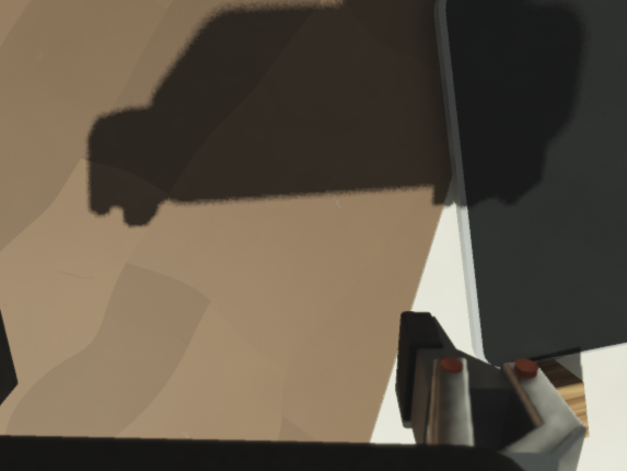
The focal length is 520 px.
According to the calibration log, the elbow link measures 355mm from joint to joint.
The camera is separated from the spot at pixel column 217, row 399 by 215mm.
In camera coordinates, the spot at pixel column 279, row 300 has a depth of 210mm.
